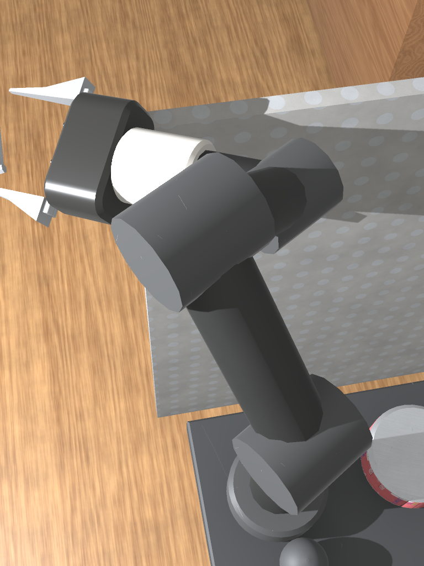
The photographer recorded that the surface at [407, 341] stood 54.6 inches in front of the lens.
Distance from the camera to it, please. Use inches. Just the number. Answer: 54.6
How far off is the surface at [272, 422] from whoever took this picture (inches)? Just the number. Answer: 18.6
